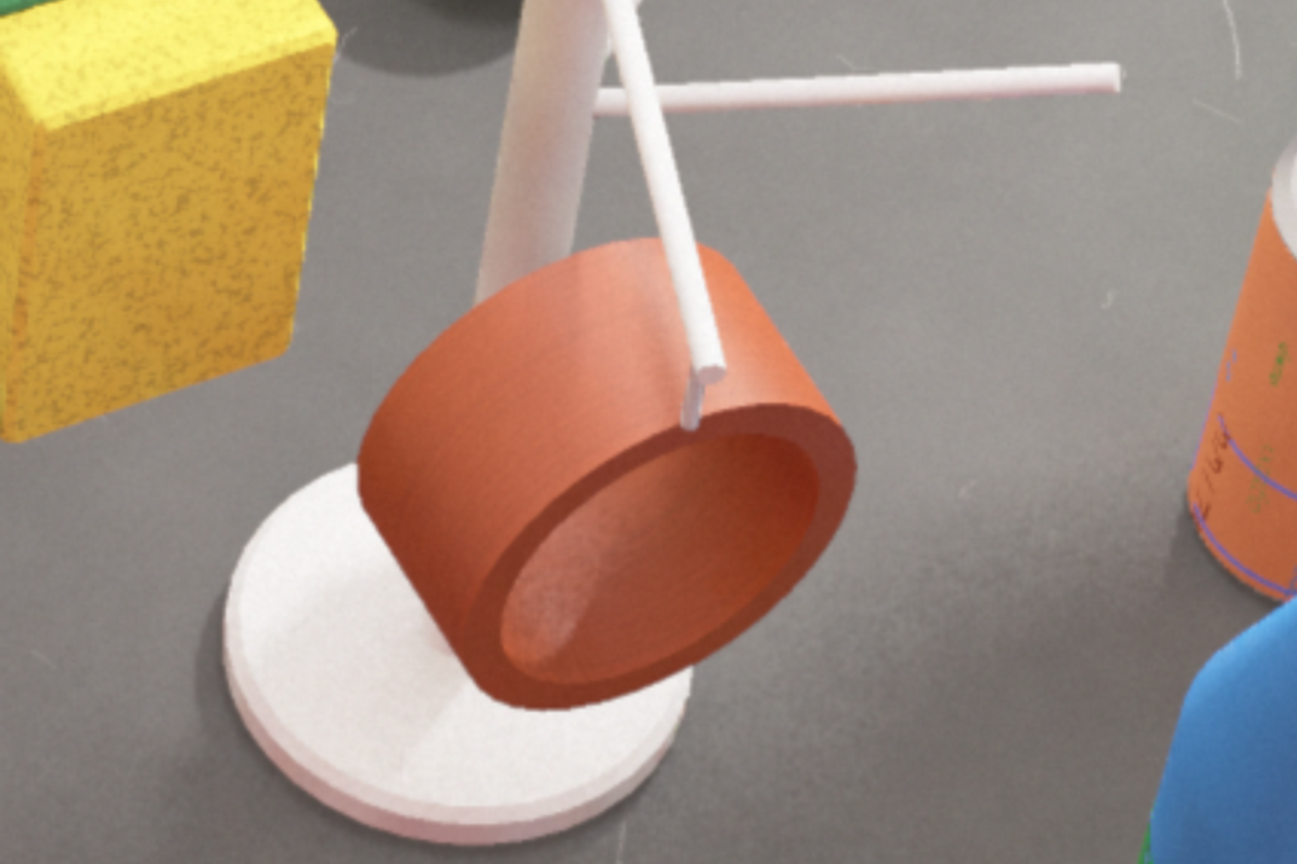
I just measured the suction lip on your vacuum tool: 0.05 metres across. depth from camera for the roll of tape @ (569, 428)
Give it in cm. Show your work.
Real size: about 9.2 cm
Opposite edges: (420, 596), (788, 351)
Size in the image = sqrt((788 - 420)^2 + (596 - 351)^2) = 442 px
Focal length: about 8260 px
Distance from the camera = focal length * real size / size in the image = 8260 * 9.2 / 442 = 171.9 cm
